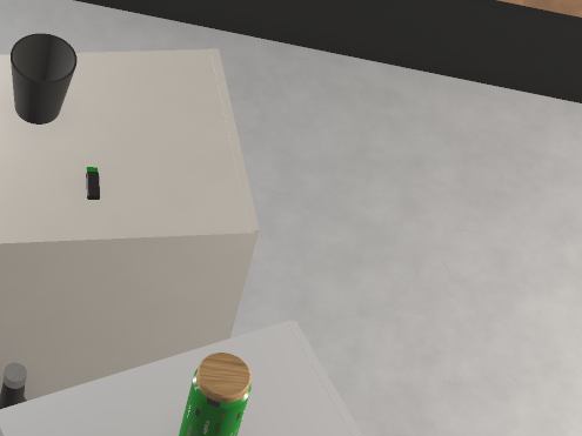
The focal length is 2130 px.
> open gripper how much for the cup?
Probably around 0.08 m.
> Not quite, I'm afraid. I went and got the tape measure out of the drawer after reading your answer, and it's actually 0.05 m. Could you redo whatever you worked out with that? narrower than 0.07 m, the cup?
Yes
